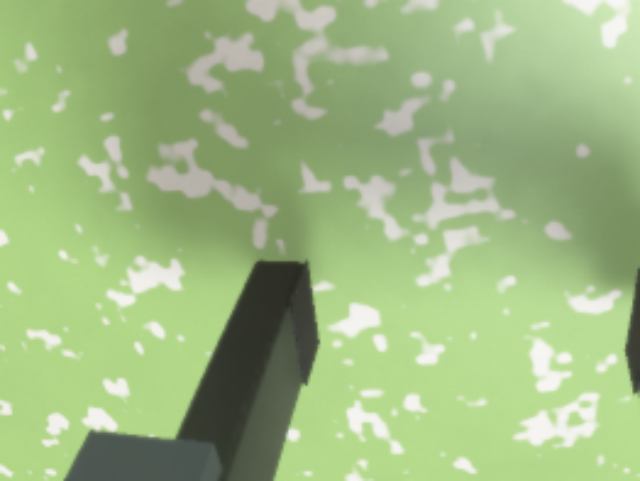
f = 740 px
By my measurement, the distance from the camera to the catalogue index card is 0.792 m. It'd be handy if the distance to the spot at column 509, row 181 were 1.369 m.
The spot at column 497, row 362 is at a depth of 0.185 m.
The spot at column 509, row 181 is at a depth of 0.159 m.
